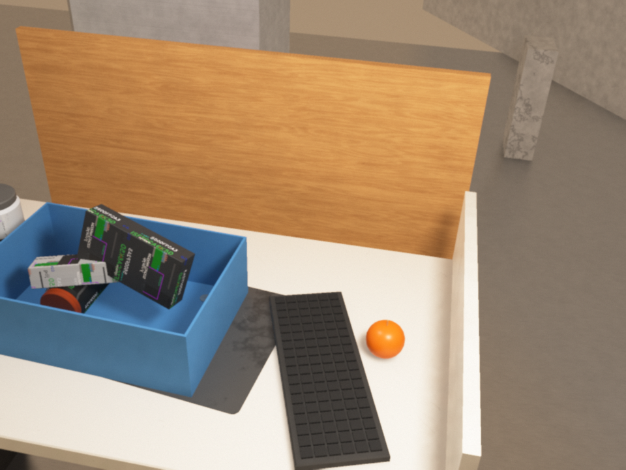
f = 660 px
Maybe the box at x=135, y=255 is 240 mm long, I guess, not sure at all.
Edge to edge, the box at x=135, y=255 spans 99 mm.
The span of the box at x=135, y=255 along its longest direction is 188 mm.
